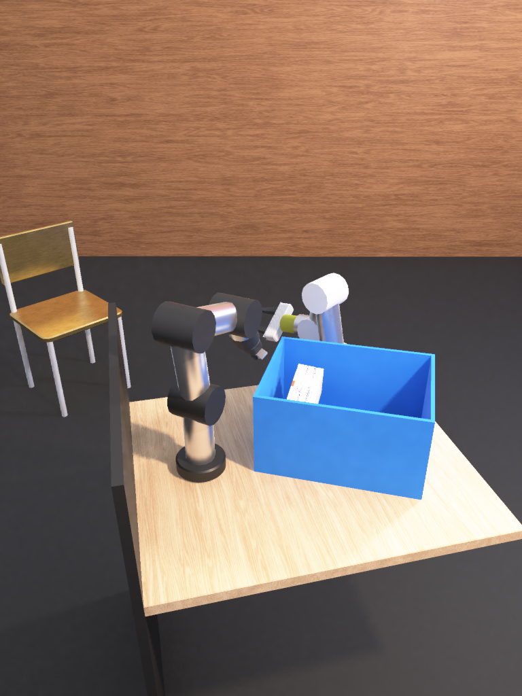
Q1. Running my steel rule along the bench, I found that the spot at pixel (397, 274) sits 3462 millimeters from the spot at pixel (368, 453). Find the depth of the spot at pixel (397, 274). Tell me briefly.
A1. Depth: 4560 millimeters.

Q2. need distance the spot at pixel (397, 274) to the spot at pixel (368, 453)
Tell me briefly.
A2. The answer is 3462 millimeters.

